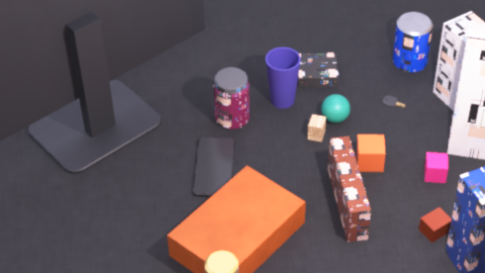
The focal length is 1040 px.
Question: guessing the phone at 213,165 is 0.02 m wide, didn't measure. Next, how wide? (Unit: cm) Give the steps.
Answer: Distance ≈ 197.4 cm
Endpoints: (196, 165), (233, 169)
Size in the image = √((233 − 196)² + (169 − 165)²) = 37 px
True size = distance × size in the image / focal length = 197.4 × 37 / 1040 = 7.0 cm
